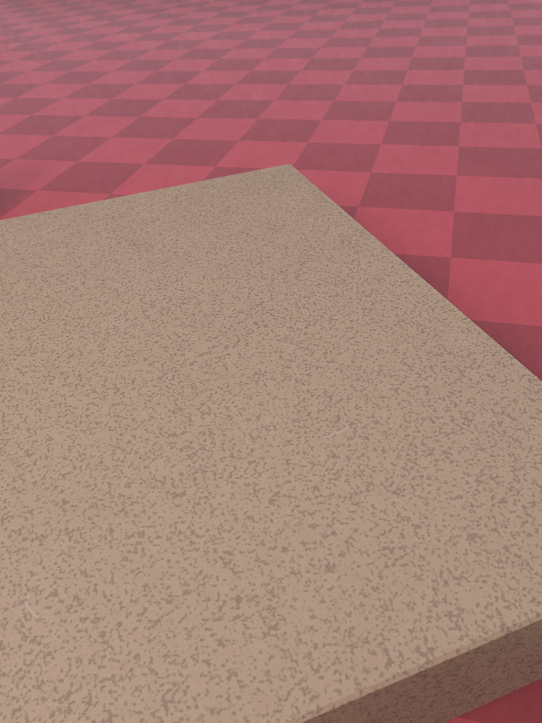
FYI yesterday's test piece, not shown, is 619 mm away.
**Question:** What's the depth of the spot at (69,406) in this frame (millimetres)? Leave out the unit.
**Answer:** 171

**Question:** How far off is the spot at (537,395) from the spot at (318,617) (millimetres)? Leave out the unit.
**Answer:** 87

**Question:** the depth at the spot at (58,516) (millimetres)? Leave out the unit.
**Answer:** 140

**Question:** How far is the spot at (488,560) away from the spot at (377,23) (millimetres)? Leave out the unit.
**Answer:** 800

